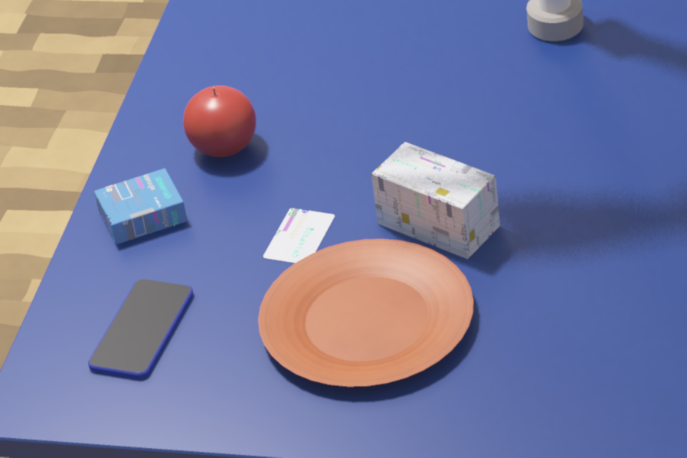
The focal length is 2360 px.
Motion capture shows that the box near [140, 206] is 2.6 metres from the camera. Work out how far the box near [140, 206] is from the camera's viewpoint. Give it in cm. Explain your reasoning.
Distance = 260.0 cm (as stated)
So the depth is 260.0 cm.
